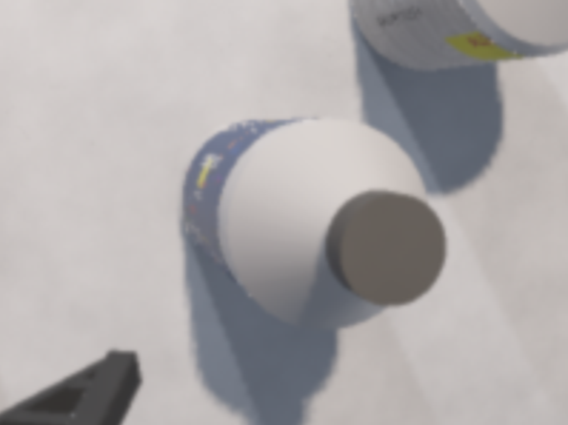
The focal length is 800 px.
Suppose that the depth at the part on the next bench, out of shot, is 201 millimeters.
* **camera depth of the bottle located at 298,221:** 227 millimeters.
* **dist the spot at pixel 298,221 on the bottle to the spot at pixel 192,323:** 156 millimeters.
